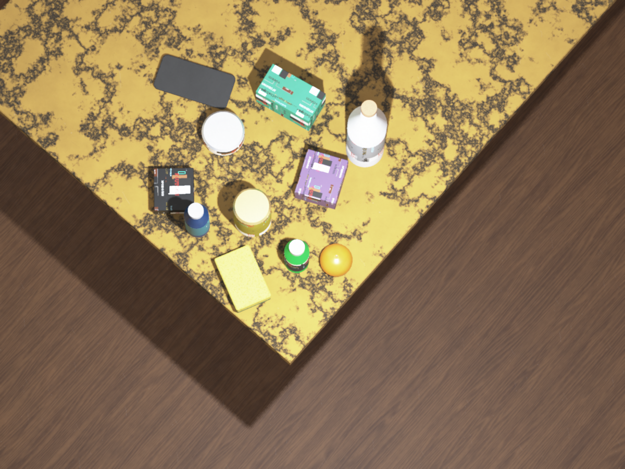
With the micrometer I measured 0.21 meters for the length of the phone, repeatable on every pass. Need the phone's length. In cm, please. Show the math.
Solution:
True size = 21.0 cm (given)
There's nothing to calculate: the length is 21.0 cm.
